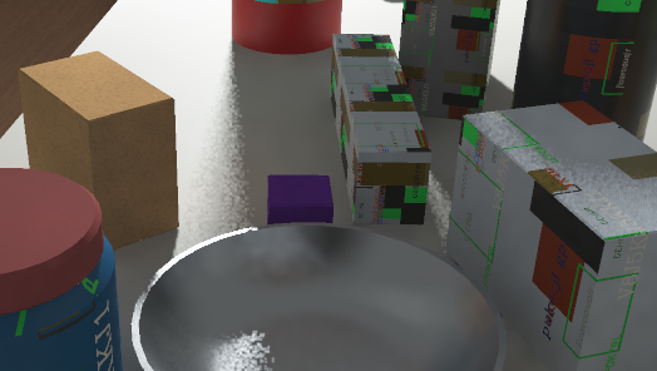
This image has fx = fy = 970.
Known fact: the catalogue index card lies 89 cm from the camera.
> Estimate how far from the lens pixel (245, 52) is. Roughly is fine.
I'd estimate 75 cm.
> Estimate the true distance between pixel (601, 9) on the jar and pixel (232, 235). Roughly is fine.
Approximately 22 cm.
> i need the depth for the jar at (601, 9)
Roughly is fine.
Looks like 51 cm.
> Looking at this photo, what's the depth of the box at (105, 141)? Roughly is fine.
Around 47 cm.
